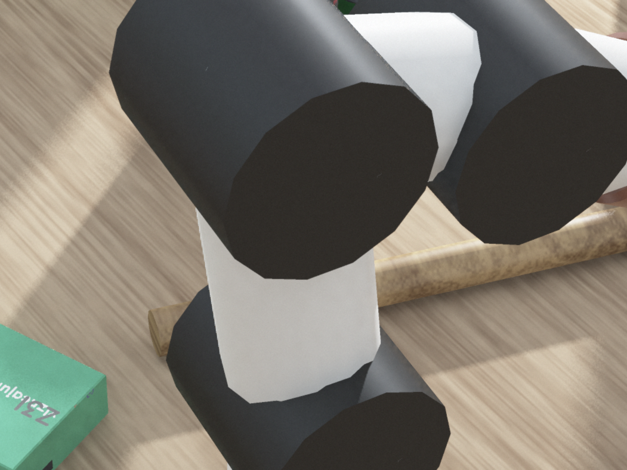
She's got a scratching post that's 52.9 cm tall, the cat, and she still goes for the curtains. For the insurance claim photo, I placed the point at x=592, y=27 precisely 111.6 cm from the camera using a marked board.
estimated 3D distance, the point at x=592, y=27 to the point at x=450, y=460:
33.5 cm
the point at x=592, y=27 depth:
111.6 cm
